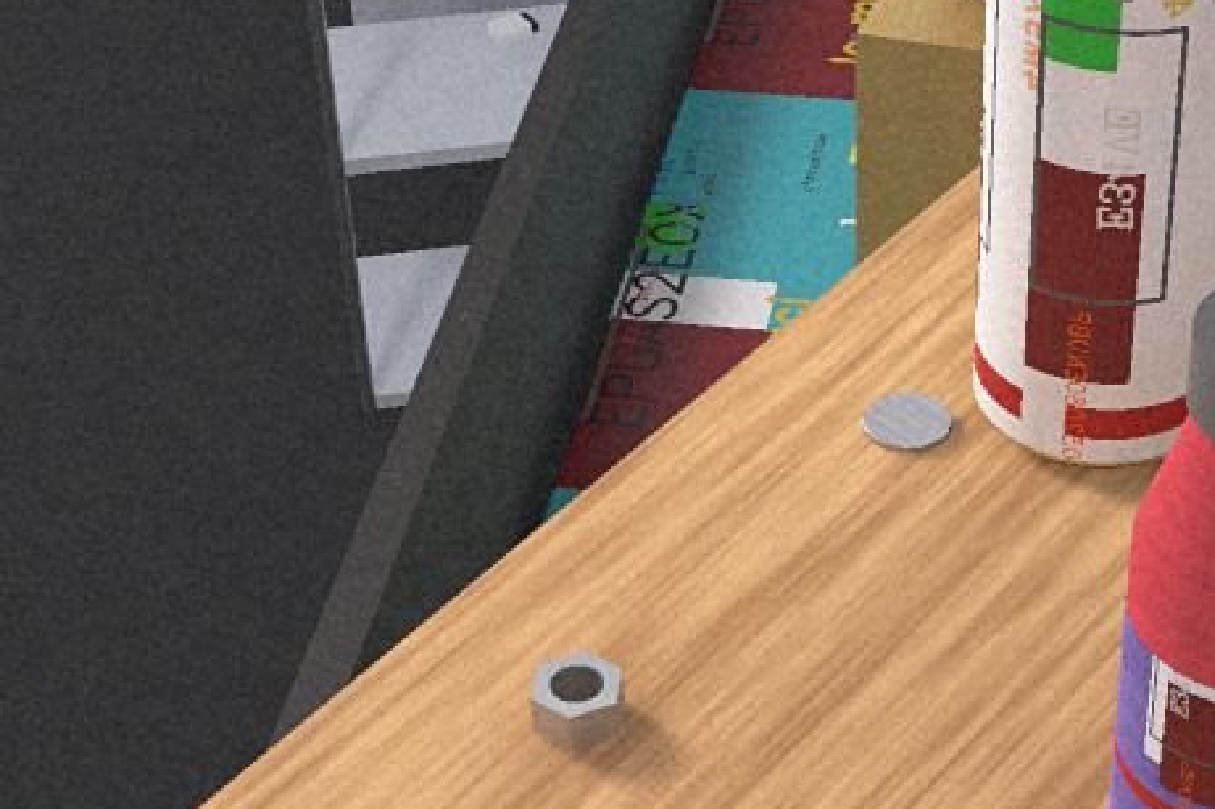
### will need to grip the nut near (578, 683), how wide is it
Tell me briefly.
Looks like 1.7 centimetres.

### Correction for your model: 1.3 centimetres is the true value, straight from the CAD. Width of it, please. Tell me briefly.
According to the information above, 1.3 centimetres.

